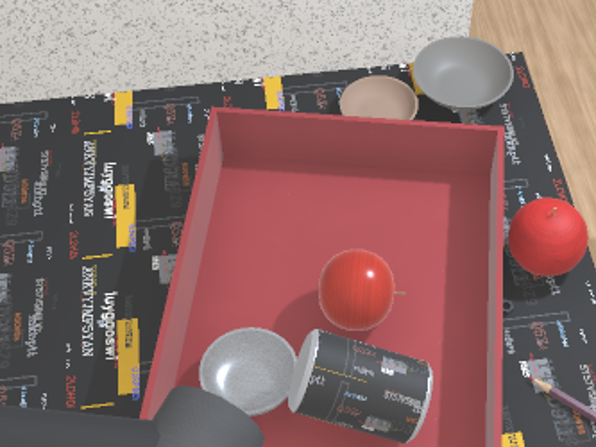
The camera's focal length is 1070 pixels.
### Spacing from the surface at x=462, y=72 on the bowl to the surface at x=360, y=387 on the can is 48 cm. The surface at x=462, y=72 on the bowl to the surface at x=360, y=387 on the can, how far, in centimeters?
48 cm

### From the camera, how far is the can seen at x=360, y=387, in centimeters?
Roughly 89.7 cm

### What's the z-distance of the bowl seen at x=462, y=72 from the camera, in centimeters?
Roughly 123.3 cm

